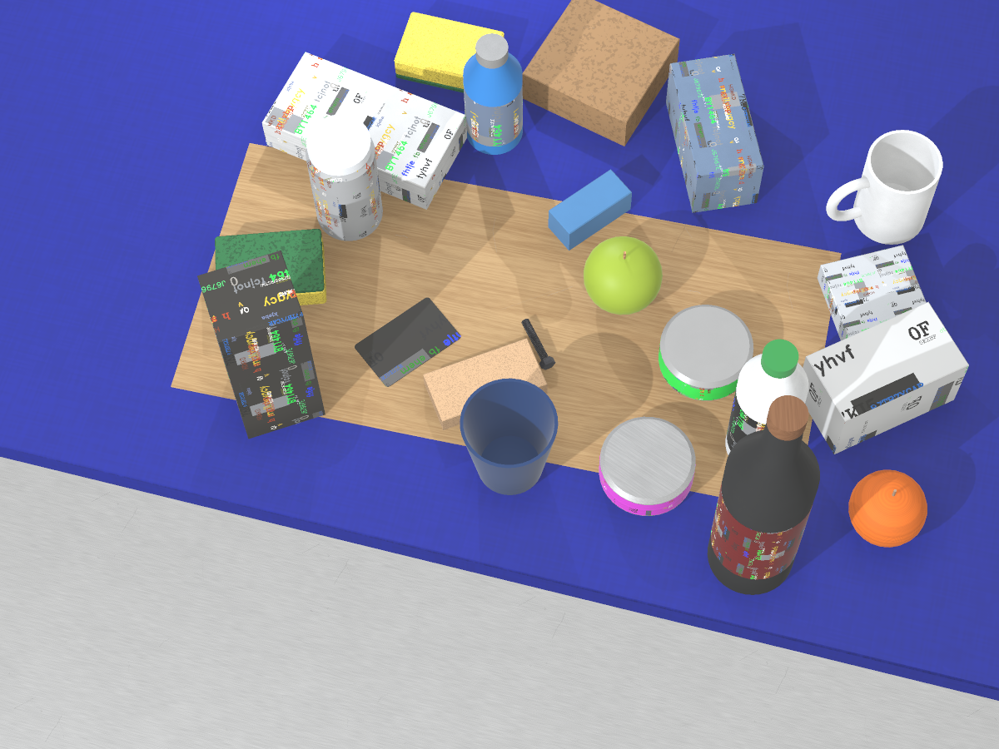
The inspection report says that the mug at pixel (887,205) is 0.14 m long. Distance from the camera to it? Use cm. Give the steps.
Actual span ≈ 14.0 cm (given)
Endpoints: (864, 234), (917, 133)
Apparent span = √((917 - 864)² + (234 - 133)²) = 114 px
Focal length ≈ 2050 px
Distance = focal length × actual span / apparent span = 2050 × 14.0 / 114 = 251.8 cm
